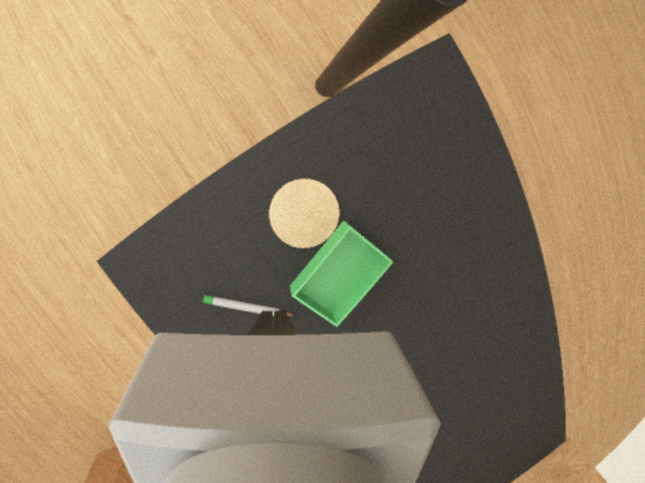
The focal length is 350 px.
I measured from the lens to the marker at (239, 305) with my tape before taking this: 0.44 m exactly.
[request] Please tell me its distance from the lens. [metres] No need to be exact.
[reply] 0.44 m.
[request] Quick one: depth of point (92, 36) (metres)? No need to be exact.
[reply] 1.01 m.
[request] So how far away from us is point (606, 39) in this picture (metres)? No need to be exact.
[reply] 1.38 m.
